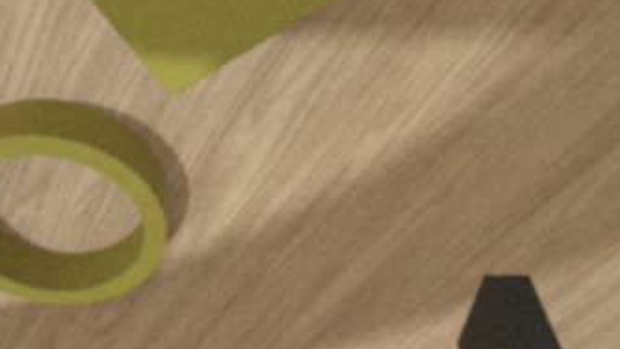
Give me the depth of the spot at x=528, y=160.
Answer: 307 mm
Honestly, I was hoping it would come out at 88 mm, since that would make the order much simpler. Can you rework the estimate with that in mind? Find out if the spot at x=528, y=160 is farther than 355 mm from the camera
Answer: no
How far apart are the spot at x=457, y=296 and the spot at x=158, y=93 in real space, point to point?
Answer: 187 mm
